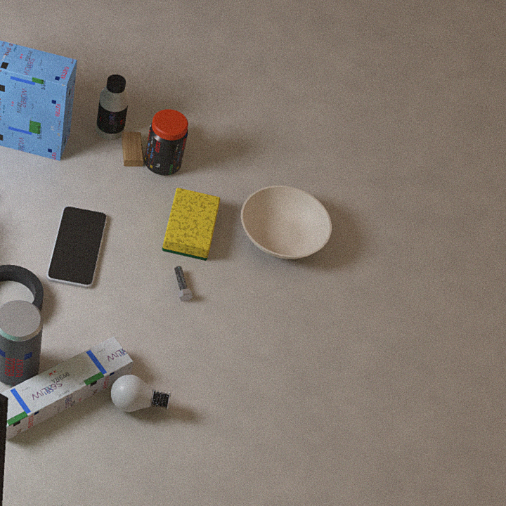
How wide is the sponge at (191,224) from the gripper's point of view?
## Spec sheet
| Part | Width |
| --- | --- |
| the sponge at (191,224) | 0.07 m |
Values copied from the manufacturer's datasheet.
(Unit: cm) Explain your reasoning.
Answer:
Actual size: about 7.0 cm, as given
There's nothing to calculate: the width is 7.0 cm.
